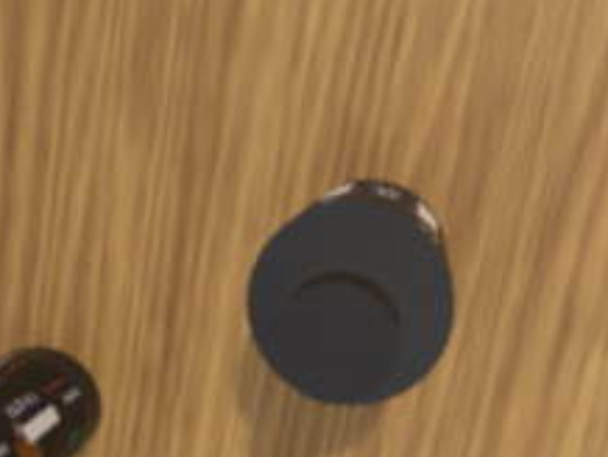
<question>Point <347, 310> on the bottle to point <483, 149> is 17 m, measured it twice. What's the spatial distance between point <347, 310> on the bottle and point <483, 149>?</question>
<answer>I think there's been a mix-up: it looks like 0.133 m, not 17 m.</answer>
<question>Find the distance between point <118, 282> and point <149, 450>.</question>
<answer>about 0.07 m</answer>
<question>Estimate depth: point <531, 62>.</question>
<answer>about 0.287 m</answer>
